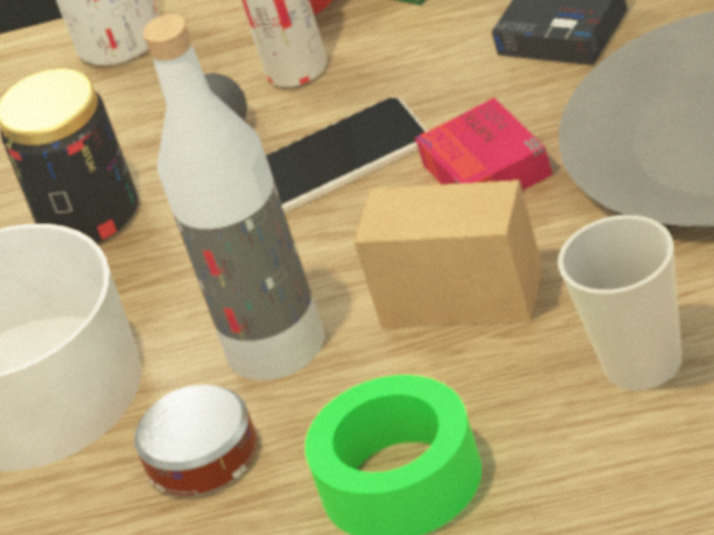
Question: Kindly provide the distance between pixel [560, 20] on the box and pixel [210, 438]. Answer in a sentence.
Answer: They're about 0.51 m apart.

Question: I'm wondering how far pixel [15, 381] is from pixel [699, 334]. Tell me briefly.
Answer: Straight line: 0.49 m.

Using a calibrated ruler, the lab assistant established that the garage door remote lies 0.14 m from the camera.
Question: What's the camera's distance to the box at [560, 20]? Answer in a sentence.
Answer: It's 2.45 m away.

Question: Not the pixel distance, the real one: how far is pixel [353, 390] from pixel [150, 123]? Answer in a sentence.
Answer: It's about 0.47 m.

